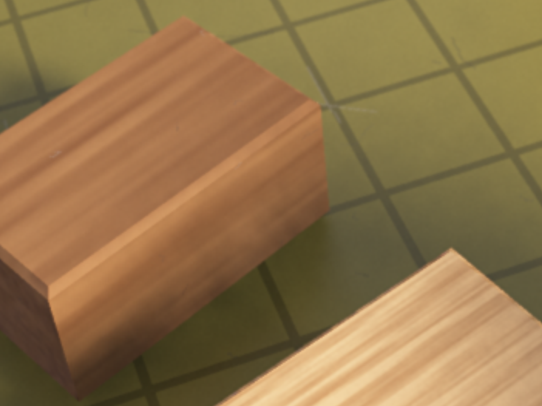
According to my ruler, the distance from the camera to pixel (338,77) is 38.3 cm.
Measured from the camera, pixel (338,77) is 38.3 cm away.
